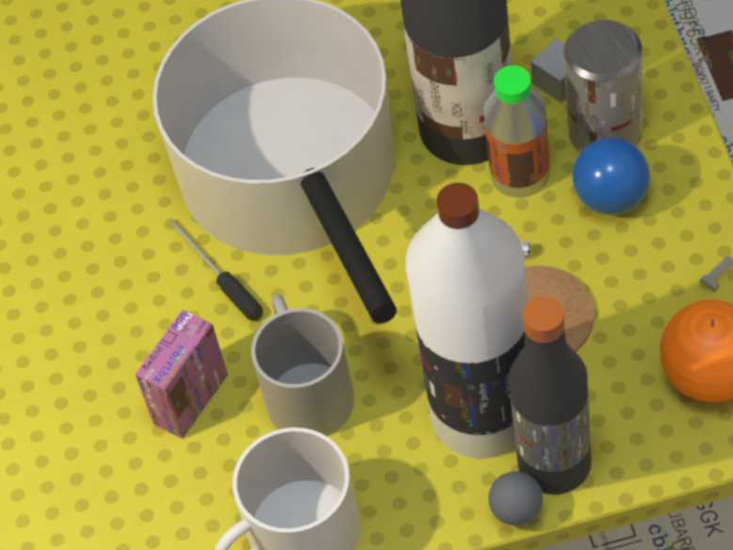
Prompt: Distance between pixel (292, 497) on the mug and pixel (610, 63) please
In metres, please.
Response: 0.45 m

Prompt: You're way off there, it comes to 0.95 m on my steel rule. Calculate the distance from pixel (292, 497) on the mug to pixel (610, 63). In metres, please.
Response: 0.95 m

